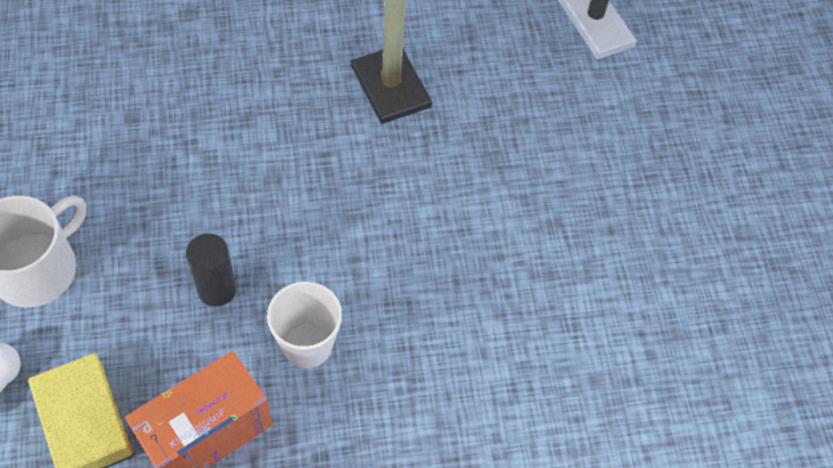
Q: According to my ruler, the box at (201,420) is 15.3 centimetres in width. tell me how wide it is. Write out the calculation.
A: Actual span = 15.3 cm (as stated)
No estimate is needed, so the answer is 15.3 cm.
